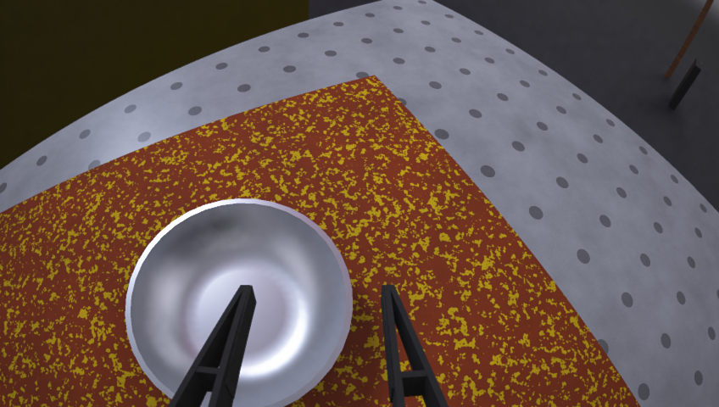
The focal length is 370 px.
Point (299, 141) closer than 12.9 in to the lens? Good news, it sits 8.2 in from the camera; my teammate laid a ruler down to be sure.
yes
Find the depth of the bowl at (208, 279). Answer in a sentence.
The depth is 5.9 in.
